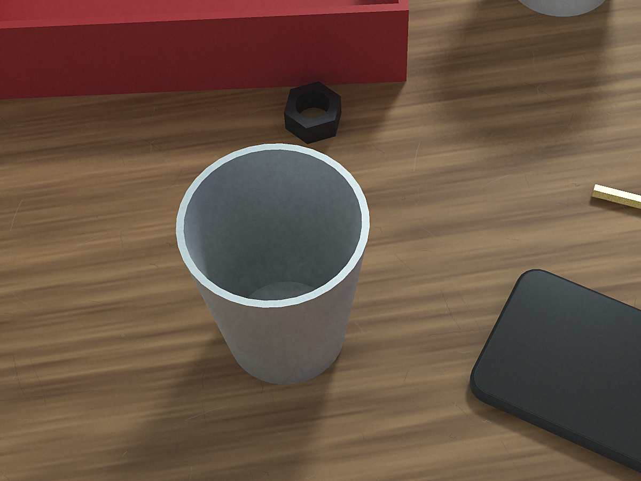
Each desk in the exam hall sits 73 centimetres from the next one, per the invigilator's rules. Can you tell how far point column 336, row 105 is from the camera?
The camera is 62.4 centimetres from point column 336, row 105.
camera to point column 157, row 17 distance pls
About 60.5 centimetres from the camera.
